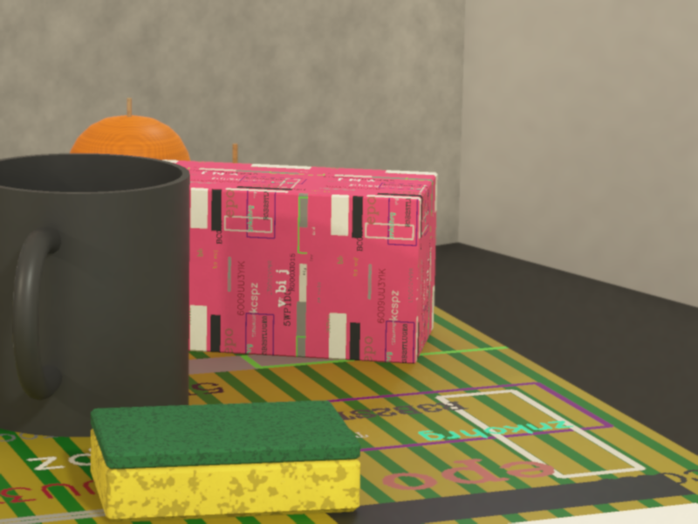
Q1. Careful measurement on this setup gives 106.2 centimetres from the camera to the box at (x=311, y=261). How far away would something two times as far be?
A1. It works out to 212.4 centimetres.

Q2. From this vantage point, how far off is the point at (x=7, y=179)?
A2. 99.7 centimetres.

